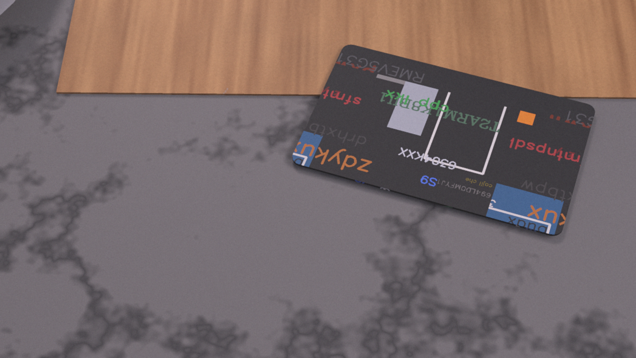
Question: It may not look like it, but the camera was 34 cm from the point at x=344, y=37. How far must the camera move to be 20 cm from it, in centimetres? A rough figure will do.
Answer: 14 cm

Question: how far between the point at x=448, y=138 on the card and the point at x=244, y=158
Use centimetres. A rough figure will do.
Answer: 6 cm

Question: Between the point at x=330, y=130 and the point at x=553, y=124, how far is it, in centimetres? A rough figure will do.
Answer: 6 cm

